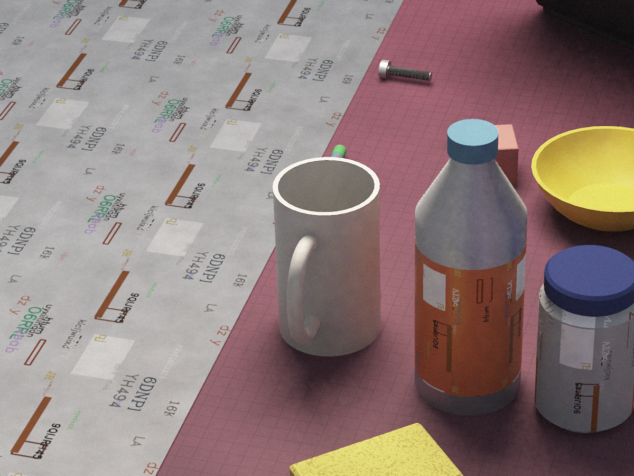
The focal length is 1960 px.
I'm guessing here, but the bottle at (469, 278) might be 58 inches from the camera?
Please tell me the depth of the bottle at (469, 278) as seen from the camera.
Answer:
45.9 inches.
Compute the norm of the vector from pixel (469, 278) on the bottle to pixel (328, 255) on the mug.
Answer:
4.3 inches.
